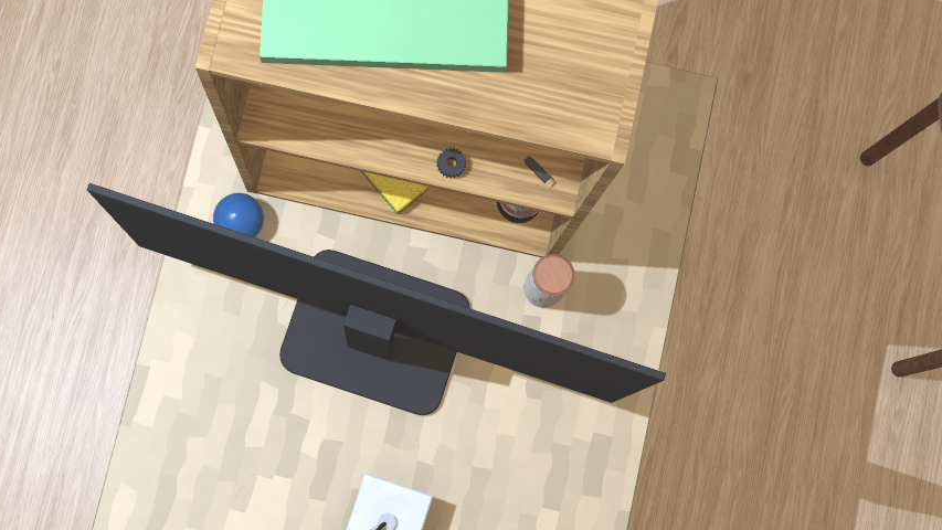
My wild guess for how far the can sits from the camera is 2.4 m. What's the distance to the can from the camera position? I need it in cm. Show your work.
Real span ≈ 5.0 cm
Endpoints: (534, 266), (563, 295)
Span in pixels = sqrt((563 - 534)^2 + (295 - 266)^2) = 41 px
Focal length ≈ 1660 px
Distance from the camera = focal length * real span / span in pixels = 1660 * 5.0 / 41 = 202.4 cm
